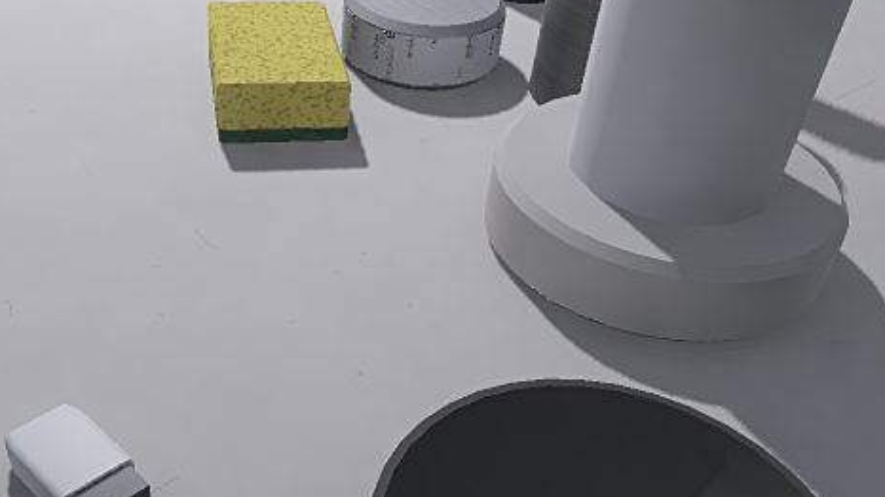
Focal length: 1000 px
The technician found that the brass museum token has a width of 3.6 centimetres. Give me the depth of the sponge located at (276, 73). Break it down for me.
Actual span ≈ 6.1 cm
Opposite edges: (211, 73), (344, 69)
Apparent span = sqrt((344 - 211)^2 + (73 - 69)^2) = 133 px
Depth = focal length * actual span / apparent span = 1000 * 6.1 / 133 = 45.9 cm
